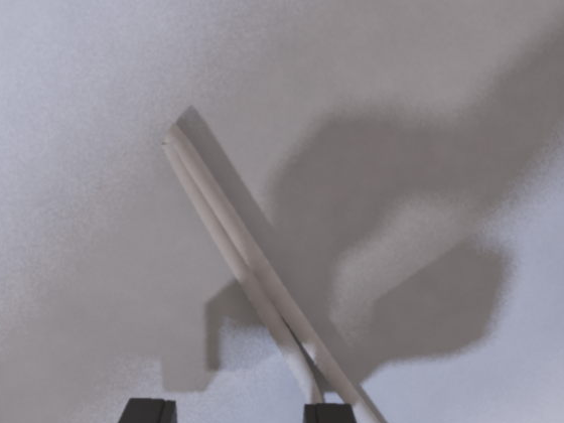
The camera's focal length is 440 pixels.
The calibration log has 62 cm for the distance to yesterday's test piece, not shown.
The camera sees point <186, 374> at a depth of 12 cm.
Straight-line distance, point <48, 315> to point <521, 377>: 13 cm.
